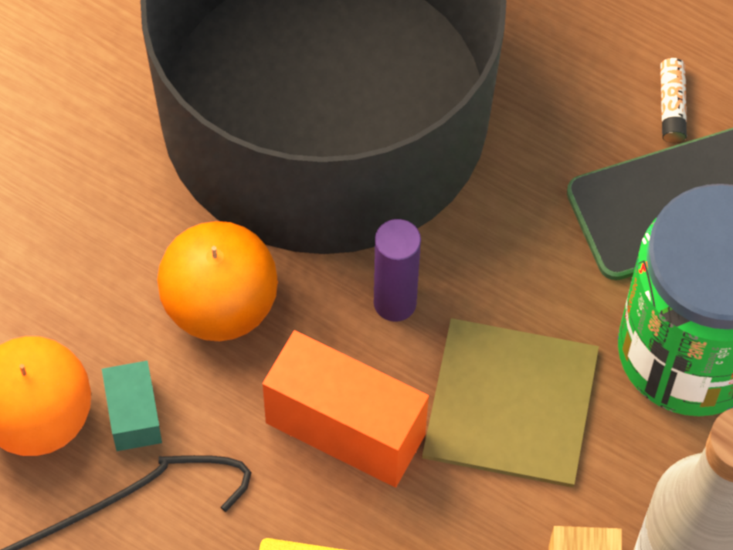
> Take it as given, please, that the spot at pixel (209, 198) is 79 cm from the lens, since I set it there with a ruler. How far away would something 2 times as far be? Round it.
158 cm.
